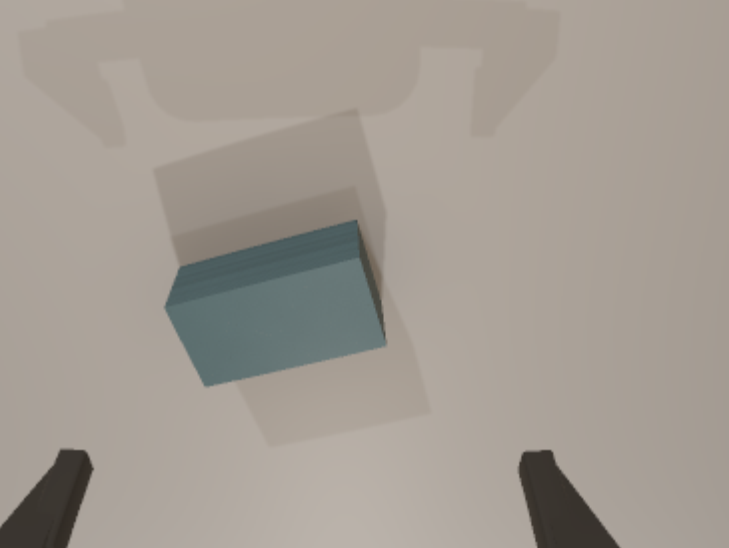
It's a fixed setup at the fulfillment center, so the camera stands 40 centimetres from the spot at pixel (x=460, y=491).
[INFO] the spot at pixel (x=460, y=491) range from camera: 40 centimetres.
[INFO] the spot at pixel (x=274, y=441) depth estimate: 37 centimetres.
